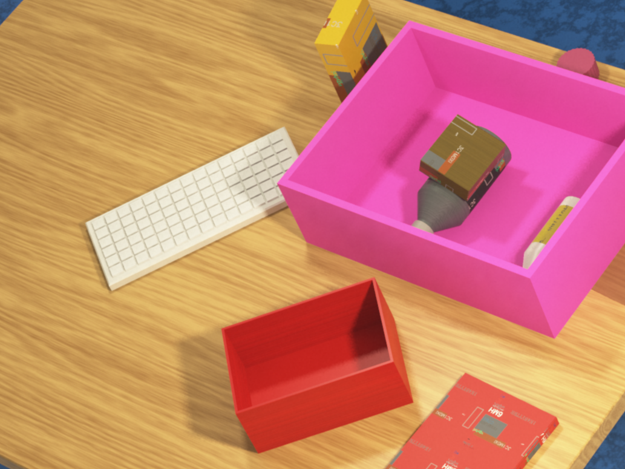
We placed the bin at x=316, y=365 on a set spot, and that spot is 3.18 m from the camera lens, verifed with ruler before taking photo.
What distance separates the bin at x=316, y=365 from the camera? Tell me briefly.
The camera is 3.18 m from the bin at x=316, y=365.
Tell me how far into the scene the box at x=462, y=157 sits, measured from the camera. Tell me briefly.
3.2 m.
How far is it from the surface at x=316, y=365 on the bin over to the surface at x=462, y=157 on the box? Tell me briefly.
It comes to 0.31 m.
